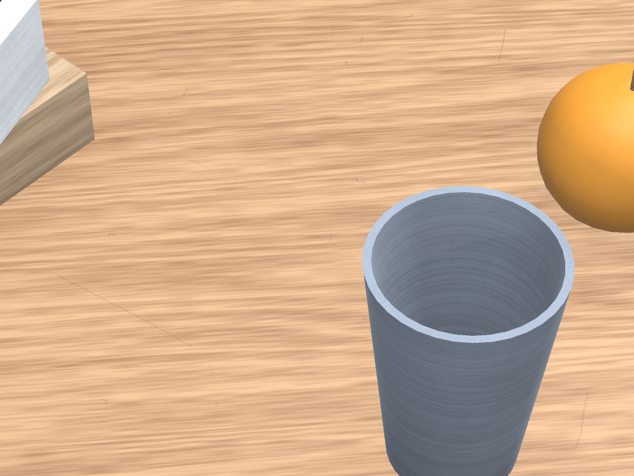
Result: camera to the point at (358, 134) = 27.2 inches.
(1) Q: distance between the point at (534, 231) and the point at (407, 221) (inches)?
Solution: It comes to 1.5 inches.
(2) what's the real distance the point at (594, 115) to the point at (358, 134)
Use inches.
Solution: I get 4.1 inches.
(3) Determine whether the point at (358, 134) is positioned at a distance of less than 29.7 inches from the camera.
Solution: Yes.
